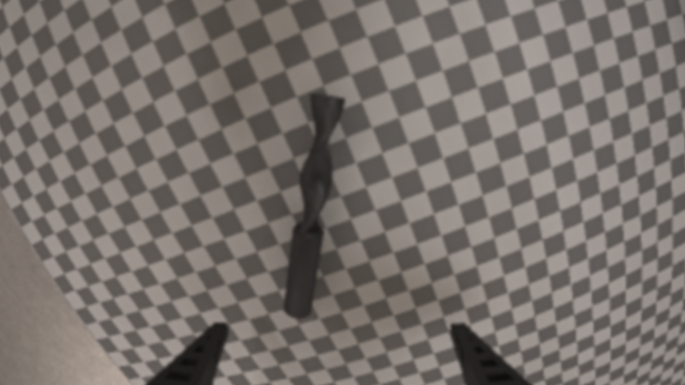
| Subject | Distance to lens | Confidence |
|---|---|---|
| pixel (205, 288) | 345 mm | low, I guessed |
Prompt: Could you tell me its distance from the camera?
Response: ~150 mm

